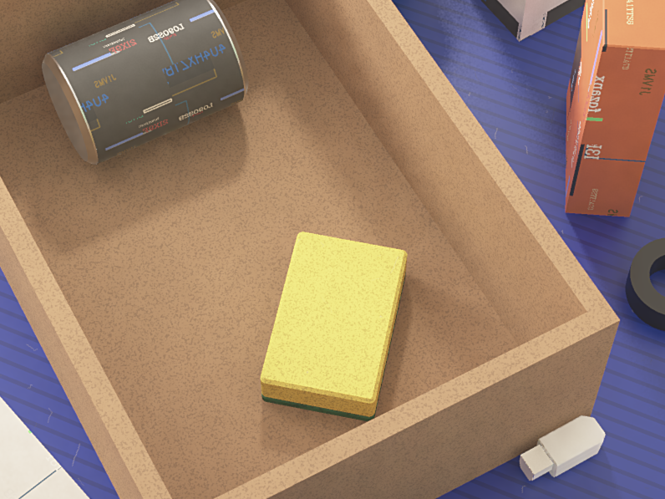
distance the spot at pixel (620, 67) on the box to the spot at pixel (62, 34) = 36 cm.
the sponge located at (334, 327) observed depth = 98.8 cm.
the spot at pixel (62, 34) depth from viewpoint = 107.8 cm.
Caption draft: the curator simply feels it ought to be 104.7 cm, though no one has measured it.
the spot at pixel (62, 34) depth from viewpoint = 107.8 cm.
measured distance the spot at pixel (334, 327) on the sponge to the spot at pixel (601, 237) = 18.5 cm.
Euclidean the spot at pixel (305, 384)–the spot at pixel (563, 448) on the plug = 15 cm.
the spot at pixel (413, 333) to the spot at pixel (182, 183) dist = 17.7 cm.
